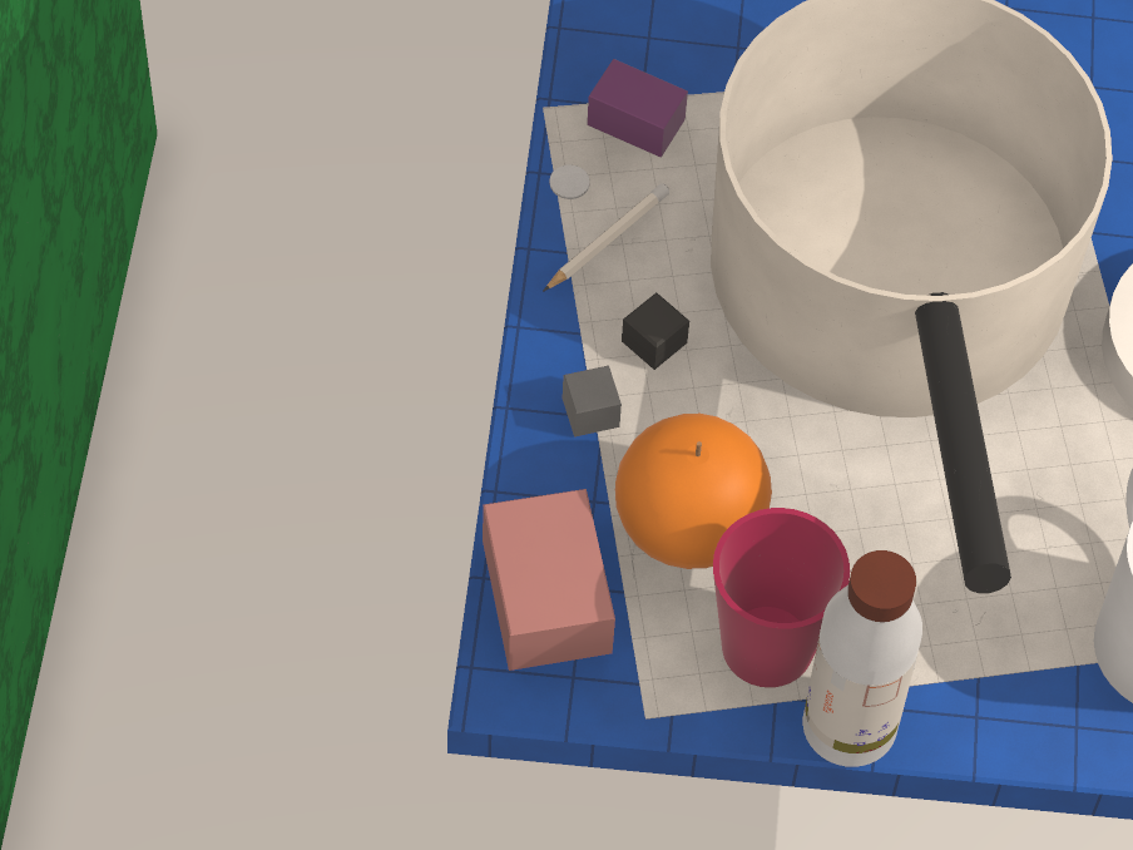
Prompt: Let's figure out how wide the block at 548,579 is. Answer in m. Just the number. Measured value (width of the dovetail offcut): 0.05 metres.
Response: 0.05

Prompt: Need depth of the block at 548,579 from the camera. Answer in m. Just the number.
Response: 1.56

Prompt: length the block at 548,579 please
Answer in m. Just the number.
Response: 0.08

